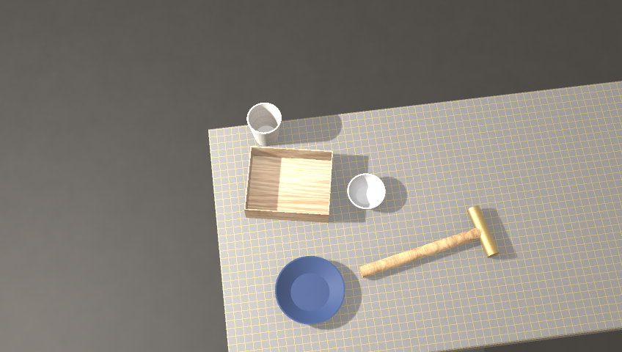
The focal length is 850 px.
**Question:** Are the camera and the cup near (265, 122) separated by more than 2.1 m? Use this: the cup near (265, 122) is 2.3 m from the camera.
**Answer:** Yes.

